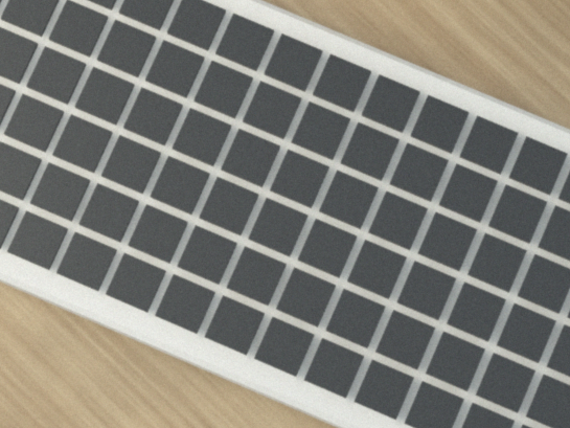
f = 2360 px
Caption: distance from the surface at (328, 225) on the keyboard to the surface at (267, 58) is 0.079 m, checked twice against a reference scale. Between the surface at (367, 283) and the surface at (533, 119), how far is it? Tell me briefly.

Straight line: 0.102 m.

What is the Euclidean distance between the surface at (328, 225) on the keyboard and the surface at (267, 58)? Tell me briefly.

Straight line: 0.079 m.

